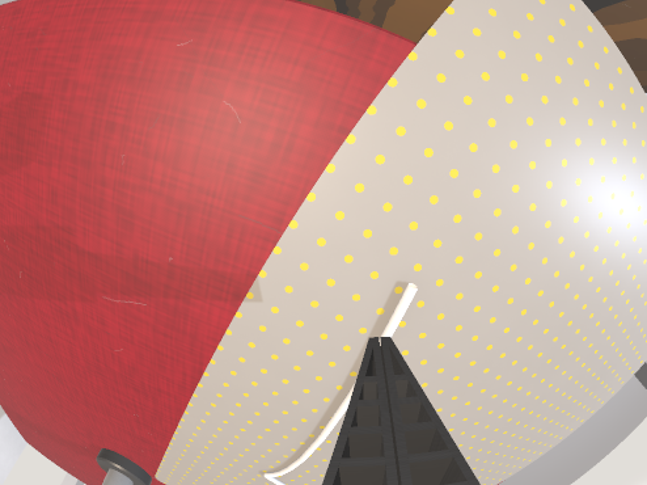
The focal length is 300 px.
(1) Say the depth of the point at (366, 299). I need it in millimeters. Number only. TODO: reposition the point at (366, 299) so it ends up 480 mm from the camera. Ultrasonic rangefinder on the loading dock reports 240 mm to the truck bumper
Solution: 159
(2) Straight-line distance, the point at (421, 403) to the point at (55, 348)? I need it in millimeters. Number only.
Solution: 327
